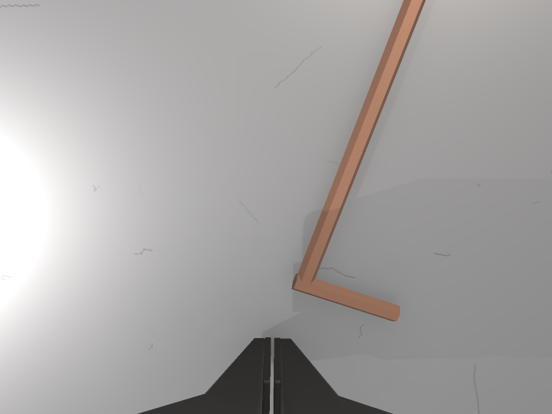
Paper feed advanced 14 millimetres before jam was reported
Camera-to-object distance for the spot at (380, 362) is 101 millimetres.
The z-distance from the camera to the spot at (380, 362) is 101 millimetres.
